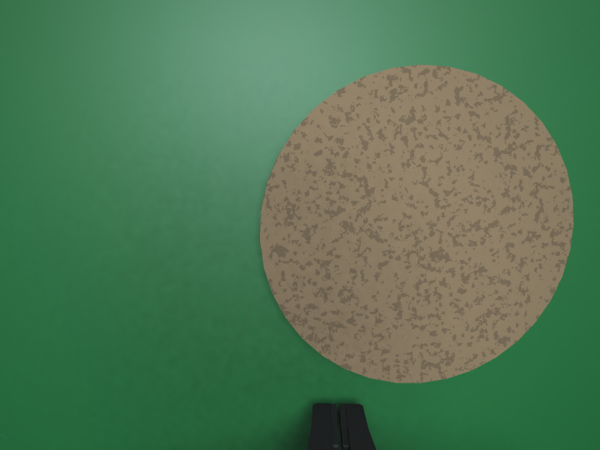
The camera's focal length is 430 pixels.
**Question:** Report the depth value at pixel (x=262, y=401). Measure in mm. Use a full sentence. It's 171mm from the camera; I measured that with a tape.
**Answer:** Pixel (x=262, y=401) sits 171mm from the camera.

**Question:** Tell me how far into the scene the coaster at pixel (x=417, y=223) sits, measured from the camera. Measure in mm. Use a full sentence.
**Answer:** The coaster at pixel (x=417, y=223) is at a depth of 162mm.

